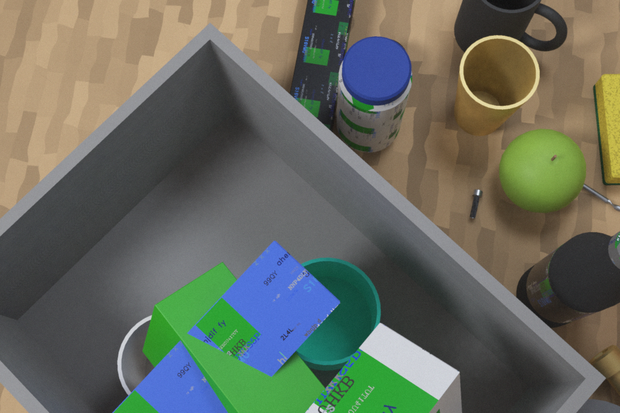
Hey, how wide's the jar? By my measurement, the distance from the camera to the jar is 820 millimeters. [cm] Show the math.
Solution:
Depth = 82.0 cm (given)
Opposite edges: (337, 92), (408, 96)
Size in pixels = √((408 − 337)² + (96 − 92)²) = 71 px
Focal length ≈ 850 px
True size = depth × size in pixels ÷ focal length = 82.0 × 71 ÷ 850 = 6.8 cm
